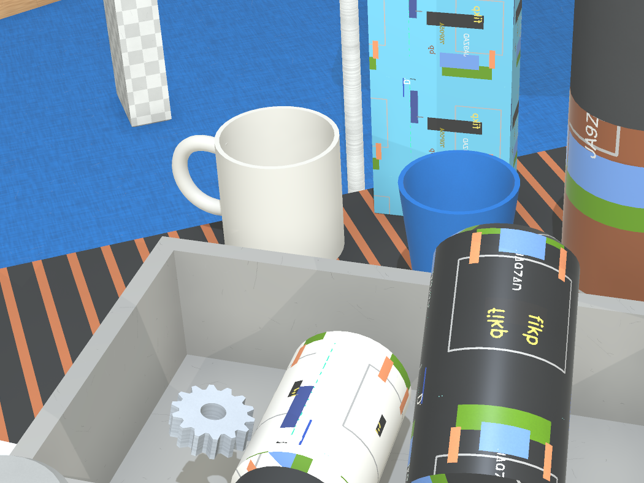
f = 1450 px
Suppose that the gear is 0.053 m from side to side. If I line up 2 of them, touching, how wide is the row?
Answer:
Going by the figure you gave, it's 0.106 m.
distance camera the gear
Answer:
It's 0.925 m away.
